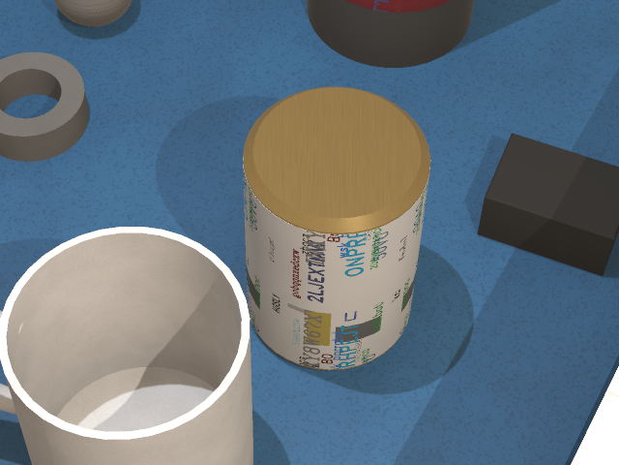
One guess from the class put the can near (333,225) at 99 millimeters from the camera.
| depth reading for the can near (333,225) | 543 millimeters |
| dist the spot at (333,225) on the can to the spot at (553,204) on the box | 146 millimeters |
